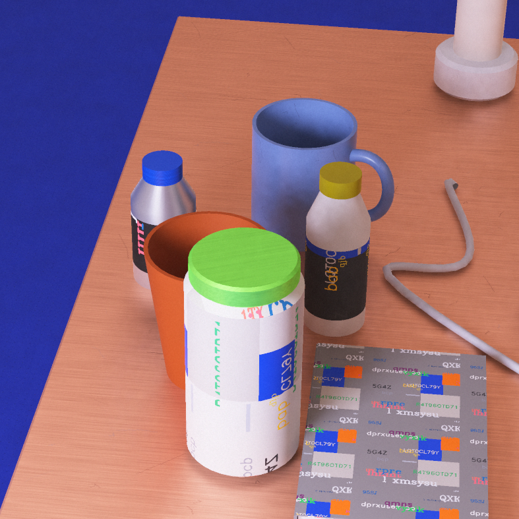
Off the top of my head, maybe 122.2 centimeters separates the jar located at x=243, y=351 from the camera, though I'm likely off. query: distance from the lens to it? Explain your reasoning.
Actual size ≈ 16.4 cm
Edges: (244, 227), (244, 476)
Size in the image = 476 − 227 = 249 px
Focal length ≈ 1570 px
Depth = focal length × actual size / size in the image = 1570 × 16.4 / 249 = 103.4 cm
